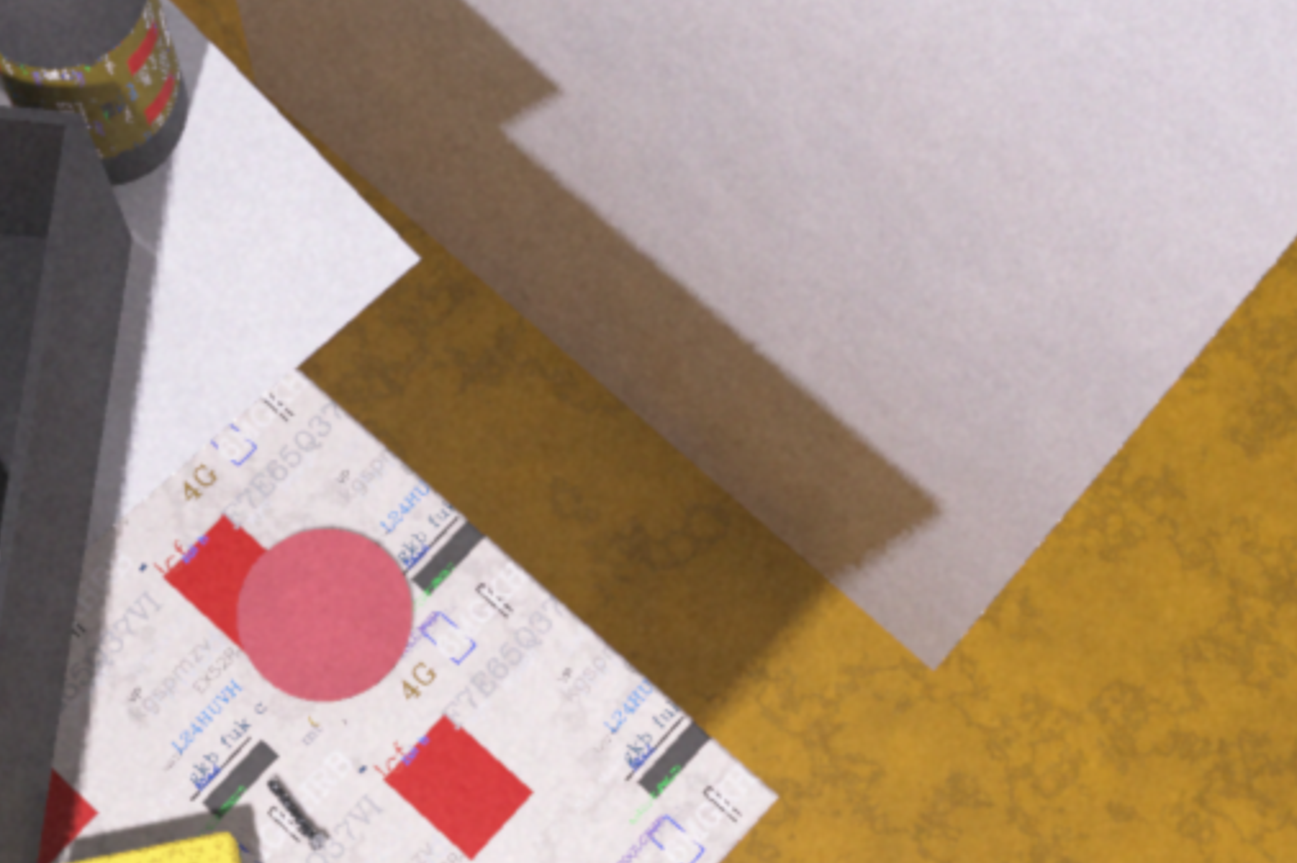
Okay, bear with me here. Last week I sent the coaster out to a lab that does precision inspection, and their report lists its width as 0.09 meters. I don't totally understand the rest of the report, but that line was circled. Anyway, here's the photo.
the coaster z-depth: 1.38 meters
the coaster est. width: 0.09 meters
